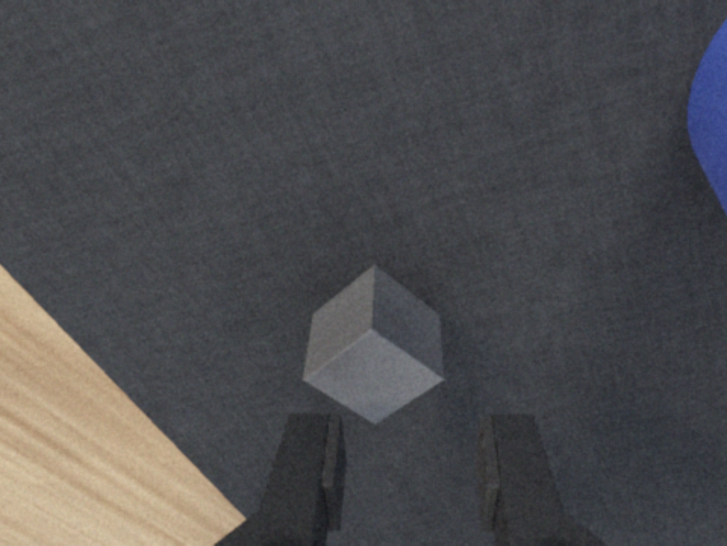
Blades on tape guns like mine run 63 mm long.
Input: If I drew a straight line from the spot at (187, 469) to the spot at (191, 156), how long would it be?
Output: 106 mm
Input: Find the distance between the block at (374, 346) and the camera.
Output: 122 mm
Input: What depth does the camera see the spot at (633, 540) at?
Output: 205 mm
